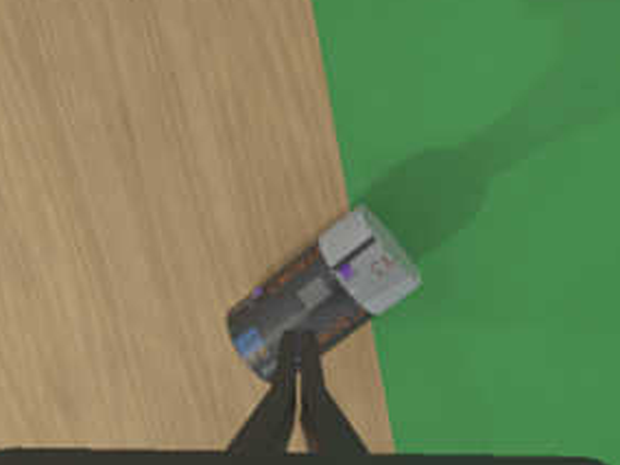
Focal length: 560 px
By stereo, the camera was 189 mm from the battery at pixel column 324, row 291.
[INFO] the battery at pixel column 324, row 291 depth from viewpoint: 189 mm
